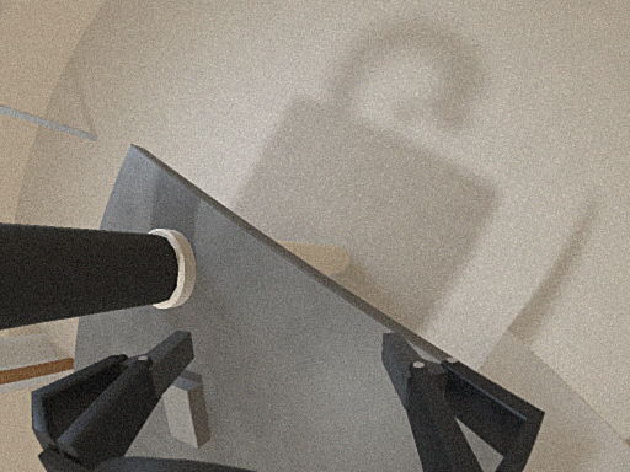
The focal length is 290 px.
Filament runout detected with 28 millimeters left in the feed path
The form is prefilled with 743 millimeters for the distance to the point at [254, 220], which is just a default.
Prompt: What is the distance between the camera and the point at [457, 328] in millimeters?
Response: 824

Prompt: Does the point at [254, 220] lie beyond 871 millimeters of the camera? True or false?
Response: True

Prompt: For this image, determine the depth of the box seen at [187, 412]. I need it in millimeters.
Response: 258

